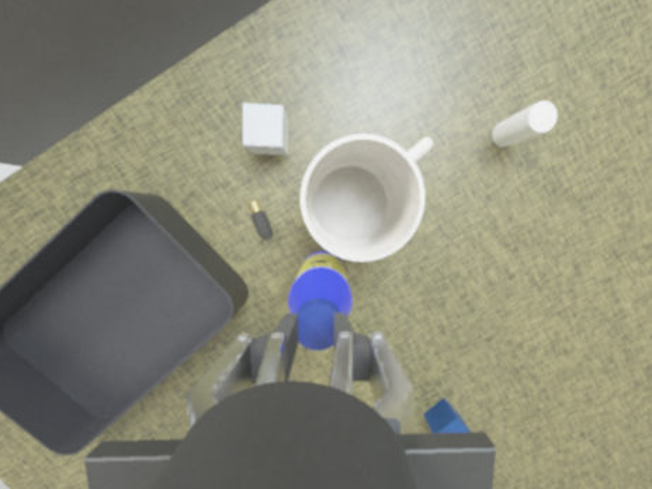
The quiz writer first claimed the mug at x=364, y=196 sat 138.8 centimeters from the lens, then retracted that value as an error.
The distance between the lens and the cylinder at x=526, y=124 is 23.9 centimeters.
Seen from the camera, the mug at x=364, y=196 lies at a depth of 29.4 centimeters.
